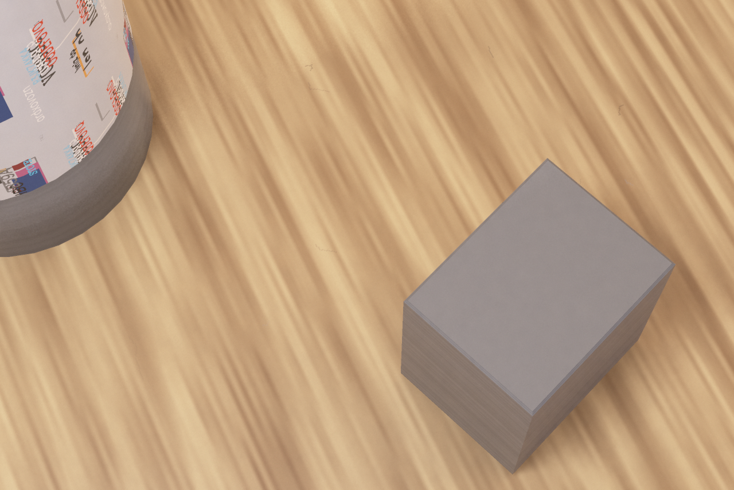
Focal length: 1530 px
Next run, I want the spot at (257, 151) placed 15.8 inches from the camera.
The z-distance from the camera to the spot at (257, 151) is 18.4 inches.
